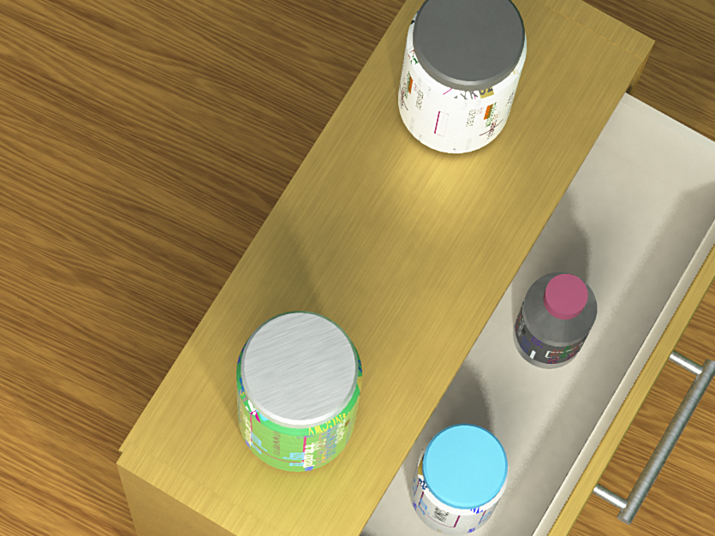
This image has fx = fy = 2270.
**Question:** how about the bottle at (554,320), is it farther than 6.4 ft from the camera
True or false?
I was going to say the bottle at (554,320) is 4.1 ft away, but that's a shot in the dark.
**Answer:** false

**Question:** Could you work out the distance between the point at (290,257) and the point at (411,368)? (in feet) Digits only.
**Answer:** 0.4

